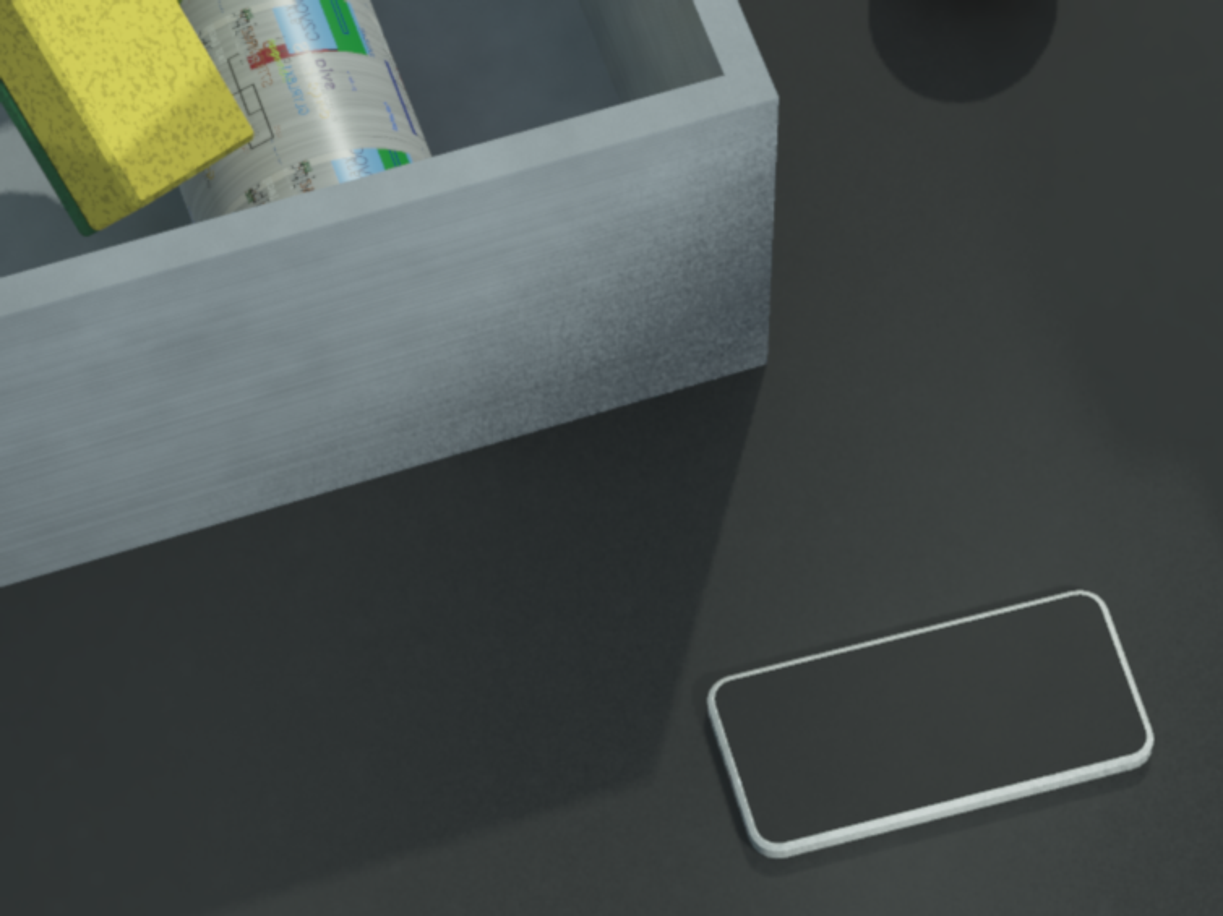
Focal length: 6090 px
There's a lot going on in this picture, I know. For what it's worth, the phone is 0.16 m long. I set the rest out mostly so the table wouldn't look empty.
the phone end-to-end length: 0.16 m
